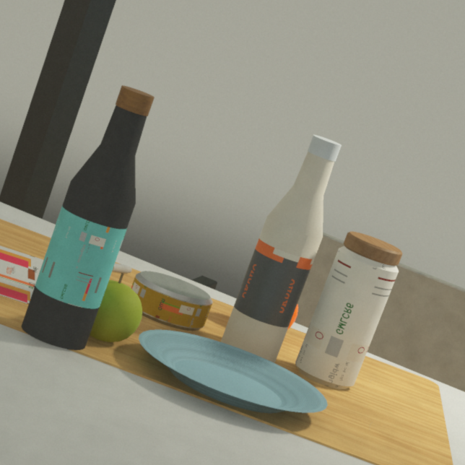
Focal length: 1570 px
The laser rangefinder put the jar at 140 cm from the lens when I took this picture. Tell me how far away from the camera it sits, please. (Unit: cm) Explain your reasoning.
Depth = 140.0 cm (your figure)
No estimate is needed, so the answer is 140.0 cm.
